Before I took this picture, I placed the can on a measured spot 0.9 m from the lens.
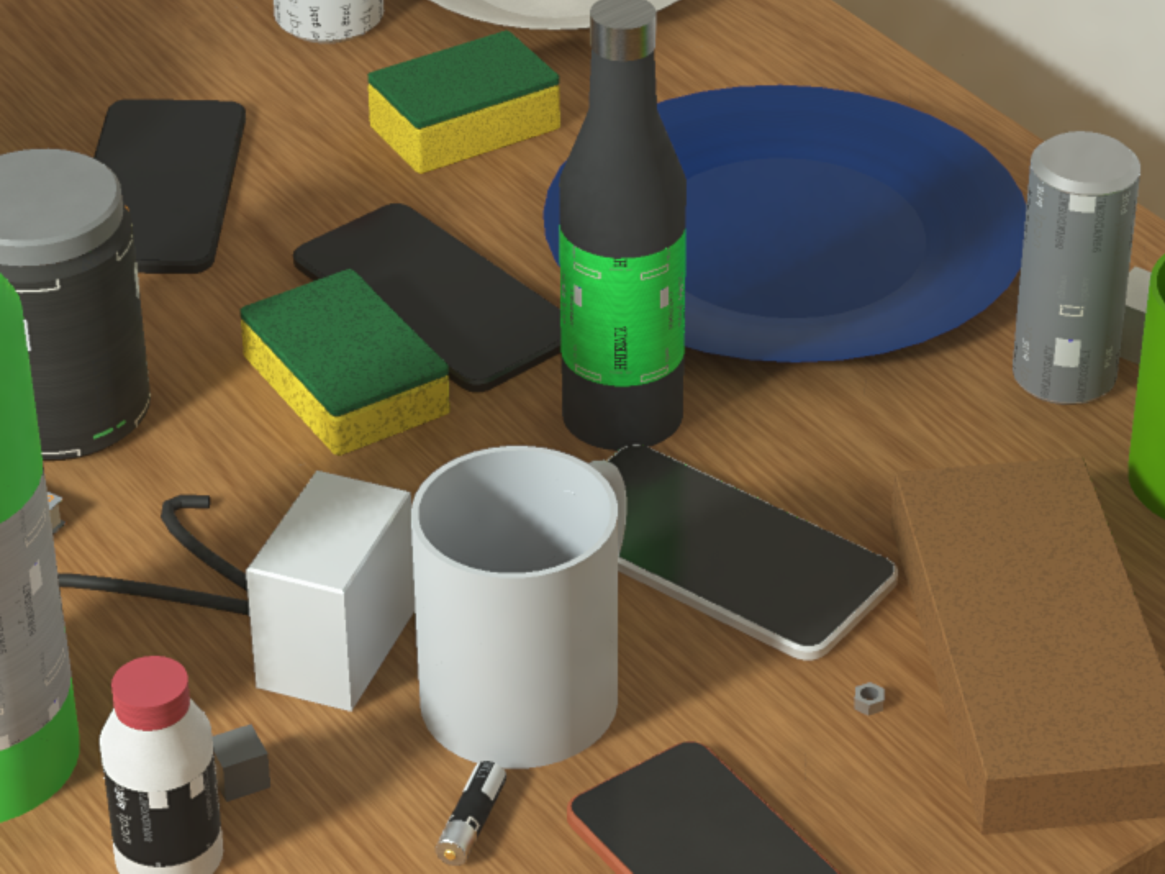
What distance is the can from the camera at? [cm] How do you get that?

Distance from the camera ≈ 90.0 cm, as given
So the depth is 90.0 cm.
